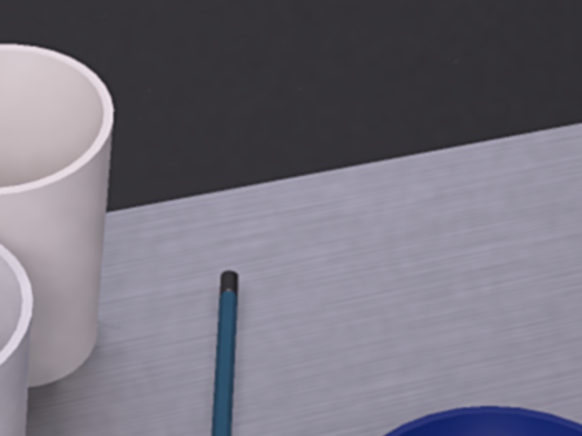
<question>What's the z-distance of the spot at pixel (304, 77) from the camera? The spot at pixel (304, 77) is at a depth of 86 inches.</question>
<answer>86 inches.</answer>
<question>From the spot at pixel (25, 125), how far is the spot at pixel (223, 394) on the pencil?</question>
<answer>4.6 inches.</answer>
